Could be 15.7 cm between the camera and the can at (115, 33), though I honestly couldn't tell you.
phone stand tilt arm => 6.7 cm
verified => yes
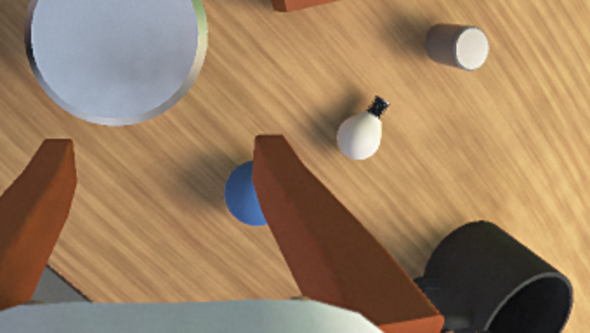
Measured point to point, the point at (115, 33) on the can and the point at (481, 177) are 29.1 cm apart.
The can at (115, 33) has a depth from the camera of 18.5 cm.
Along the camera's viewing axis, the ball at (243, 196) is 29.8 cm out.
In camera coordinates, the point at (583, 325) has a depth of 47.2 cm.
